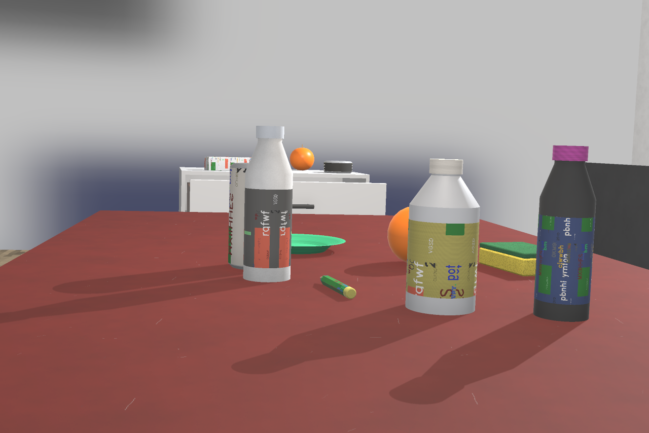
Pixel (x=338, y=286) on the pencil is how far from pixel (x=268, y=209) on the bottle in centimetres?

11.6

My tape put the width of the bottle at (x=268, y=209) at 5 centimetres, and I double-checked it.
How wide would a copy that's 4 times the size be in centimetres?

20

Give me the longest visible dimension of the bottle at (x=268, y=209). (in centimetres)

16.5

